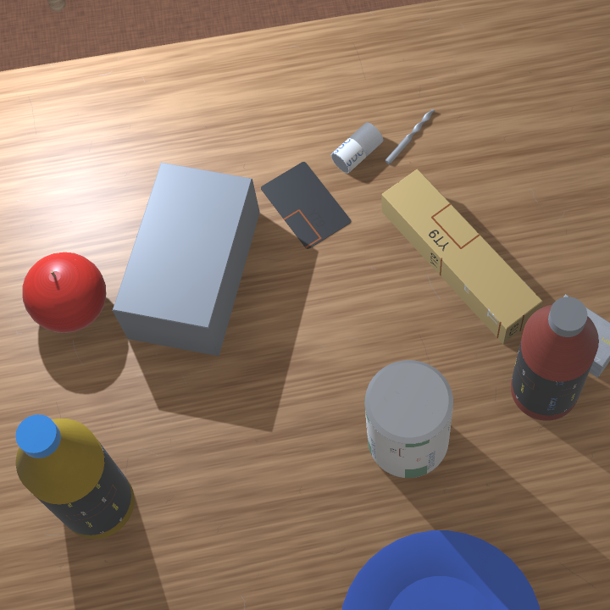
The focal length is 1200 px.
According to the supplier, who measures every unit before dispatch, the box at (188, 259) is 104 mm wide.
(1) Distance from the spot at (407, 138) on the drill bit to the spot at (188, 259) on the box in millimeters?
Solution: 270
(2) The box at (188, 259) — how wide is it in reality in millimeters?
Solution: 104
